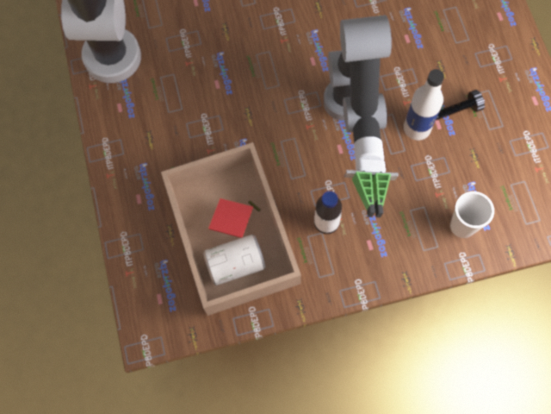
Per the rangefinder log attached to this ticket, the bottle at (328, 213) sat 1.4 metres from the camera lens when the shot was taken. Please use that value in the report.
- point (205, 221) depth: 1.5 metres
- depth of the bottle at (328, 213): 1.4 metres
